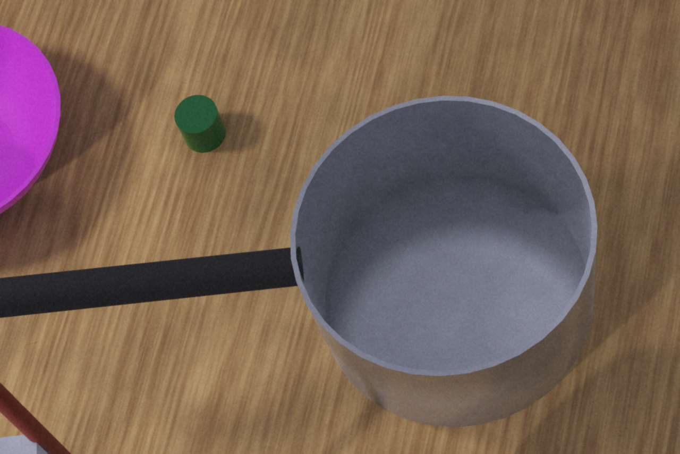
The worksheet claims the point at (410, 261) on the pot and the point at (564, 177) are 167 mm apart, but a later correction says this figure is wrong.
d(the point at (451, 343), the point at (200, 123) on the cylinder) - 215 mm
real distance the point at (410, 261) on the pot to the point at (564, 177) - 116 mm
